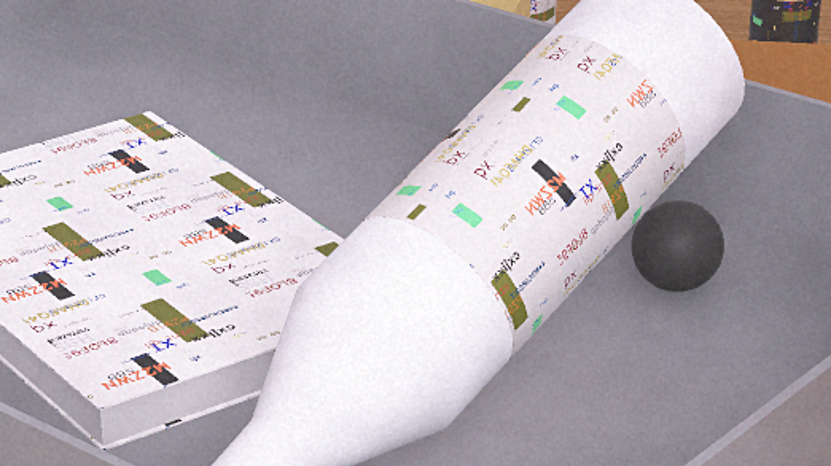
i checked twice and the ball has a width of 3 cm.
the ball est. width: 3 cm
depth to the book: 79 cm
